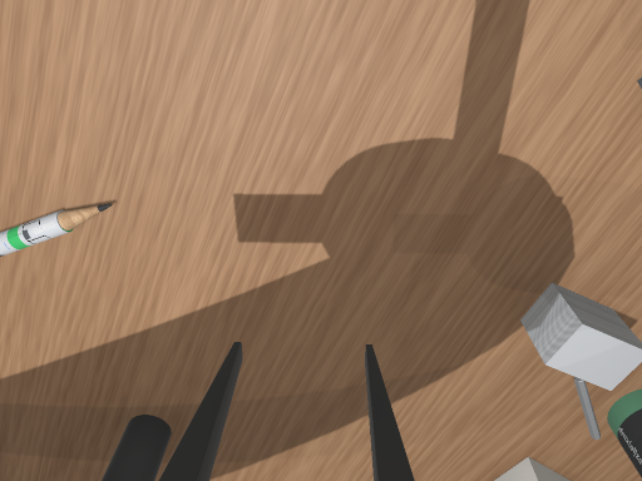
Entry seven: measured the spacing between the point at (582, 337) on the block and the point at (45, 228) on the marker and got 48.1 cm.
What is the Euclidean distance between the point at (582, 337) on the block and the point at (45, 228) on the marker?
48.1 cm

